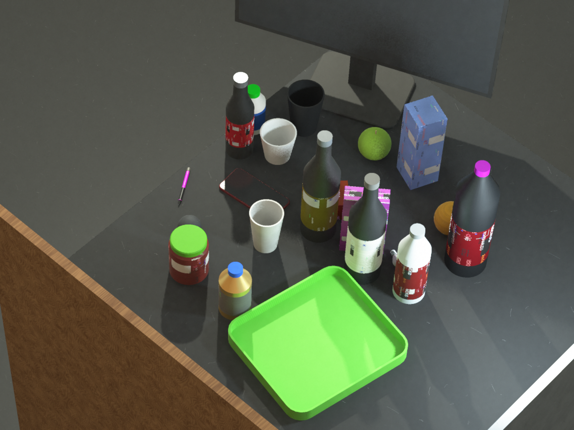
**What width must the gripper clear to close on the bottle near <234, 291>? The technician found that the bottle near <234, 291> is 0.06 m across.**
0.06 m

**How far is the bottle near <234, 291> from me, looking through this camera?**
About 3.43 m

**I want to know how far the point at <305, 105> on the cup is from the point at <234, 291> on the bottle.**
About 0.52 m

